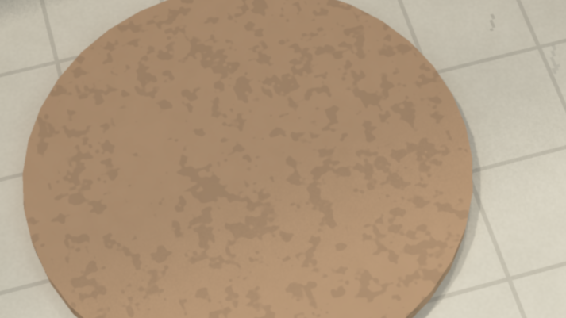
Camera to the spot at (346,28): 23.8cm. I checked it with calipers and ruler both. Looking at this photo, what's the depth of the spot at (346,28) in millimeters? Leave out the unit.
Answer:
238
